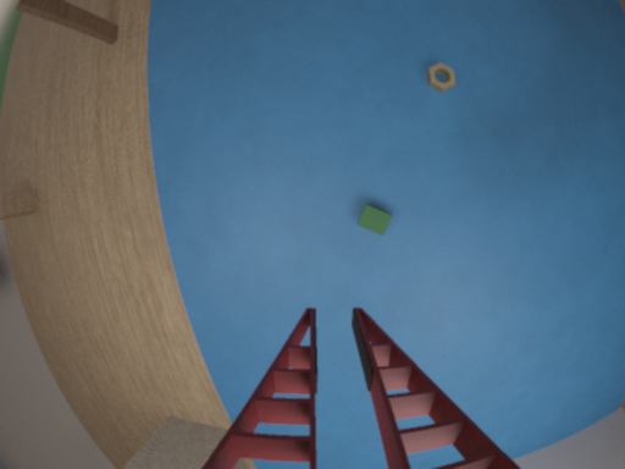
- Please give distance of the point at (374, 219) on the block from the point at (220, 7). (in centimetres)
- 49.4 centimeters
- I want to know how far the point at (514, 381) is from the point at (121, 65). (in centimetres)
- 232.3 centimeters
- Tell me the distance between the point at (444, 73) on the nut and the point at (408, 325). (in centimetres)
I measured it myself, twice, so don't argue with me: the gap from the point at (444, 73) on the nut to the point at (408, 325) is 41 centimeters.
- 41 centimeters
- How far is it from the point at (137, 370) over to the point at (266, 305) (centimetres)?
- 199.9 centimeters
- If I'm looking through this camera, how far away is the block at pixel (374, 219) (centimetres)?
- 38.1 centimeters
